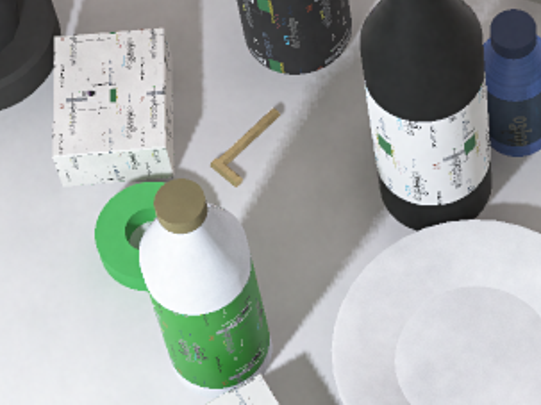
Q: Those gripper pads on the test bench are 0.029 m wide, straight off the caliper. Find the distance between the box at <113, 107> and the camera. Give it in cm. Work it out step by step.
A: Real size ≈ 7.9 cm
Opposite edges: (54, 107), (172, 107)
Size in pixels = 172 - 54 = 118 px
Focal length ≈ 2600 px
Depth = focal length * real size / size in pixels = 2600 * 7.9 / 118 = 174.1 cm
